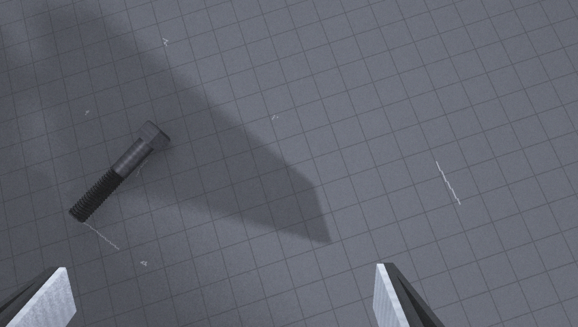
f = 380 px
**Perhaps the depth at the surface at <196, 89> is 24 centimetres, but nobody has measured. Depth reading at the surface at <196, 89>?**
roughly 13.1 centimetres

